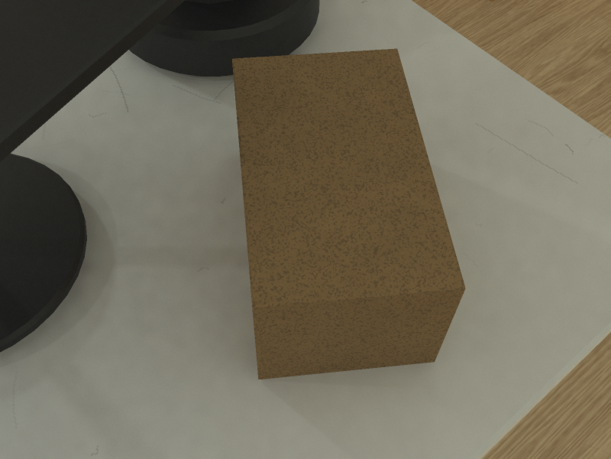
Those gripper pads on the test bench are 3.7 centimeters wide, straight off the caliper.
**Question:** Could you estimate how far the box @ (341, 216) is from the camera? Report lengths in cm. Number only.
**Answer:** 28.2

